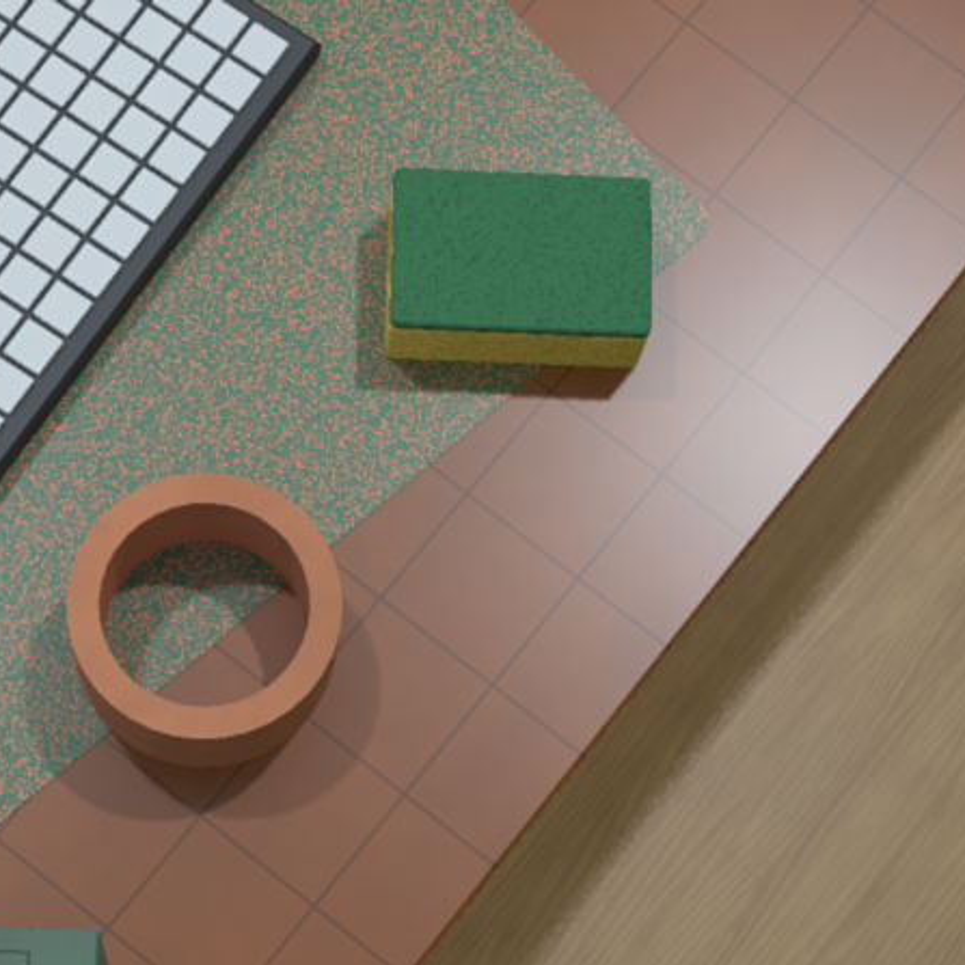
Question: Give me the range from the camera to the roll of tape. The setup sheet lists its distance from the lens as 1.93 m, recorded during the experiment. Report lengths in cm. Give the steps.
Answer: Distance from the camera ~ 193.0 cm (given)
No estimate is needed, so the answer is 193.0 cm.
